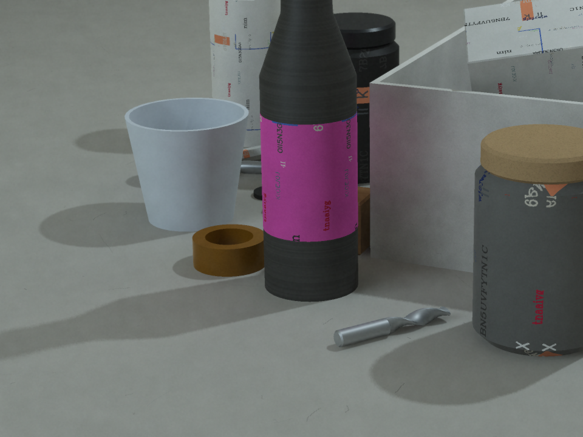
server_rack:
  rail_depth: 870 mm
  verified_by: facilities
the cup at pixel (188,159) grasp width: 73 mm
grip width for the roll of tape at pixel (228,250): 46 mm
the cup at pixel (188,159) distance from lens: 1149 mm
